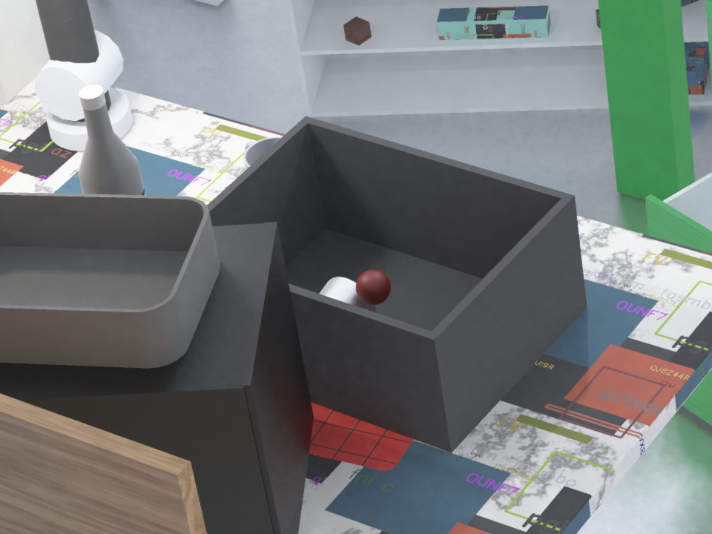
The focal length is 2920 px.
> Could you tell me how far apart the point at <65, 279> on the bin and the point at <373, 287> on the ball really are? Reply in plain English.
In the real scene, the point at <65, 279> on the bin and the point at <373, 287> on the ball are separated by 1.4 feet, point to point.
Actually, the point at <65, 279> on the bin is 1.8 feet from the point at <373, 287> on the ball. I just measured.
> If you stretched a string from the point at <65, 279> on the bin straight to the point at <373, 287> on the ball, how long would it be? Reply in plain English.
In the real scene, the point at <65, 279> on the bin and the point at <373, 287> on the ball are separated by 1.8 feet, point to point.
